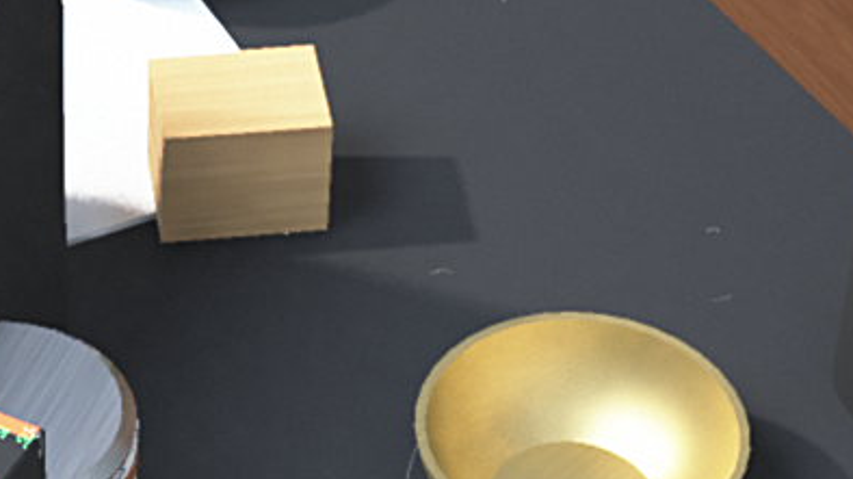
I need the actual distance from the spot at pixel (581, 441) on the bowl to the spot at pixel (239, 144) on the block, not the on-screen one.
approximately 0.14 metres

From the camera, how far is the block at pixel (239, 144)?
approximately 1.24 metres

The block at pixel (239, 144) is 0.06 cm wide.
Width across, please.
That 0.06 cm doesn't fit this picture. I'd estimate 0.06 metres.

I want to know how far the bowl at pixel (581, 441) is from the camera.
approximately 1.21 metres

